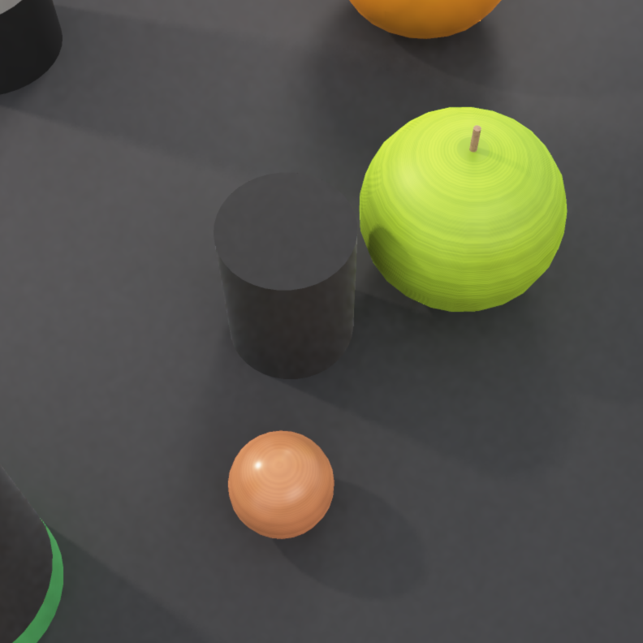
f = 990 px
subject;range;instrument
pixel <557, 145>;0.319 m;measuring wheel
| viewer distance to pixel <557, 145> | 0.319 m |
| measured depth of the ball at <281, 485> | 0.235 m |
